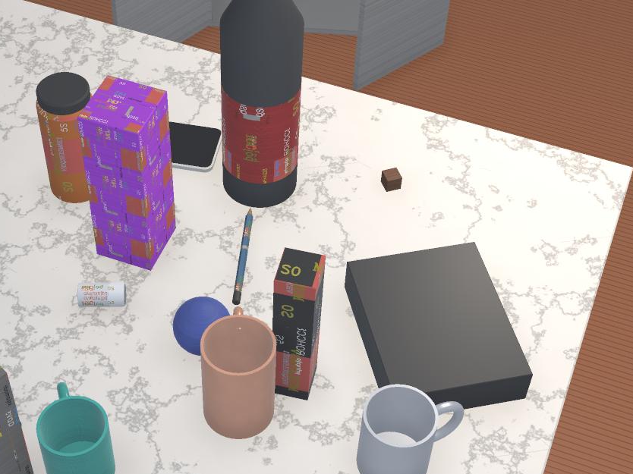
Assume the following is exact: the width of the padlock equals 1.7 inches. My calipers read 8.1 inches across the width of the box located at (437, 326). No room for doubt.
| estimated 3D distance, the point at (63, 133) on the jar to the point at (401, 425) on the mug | 26 inches |
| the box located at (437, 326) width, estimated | 8.1 inches |
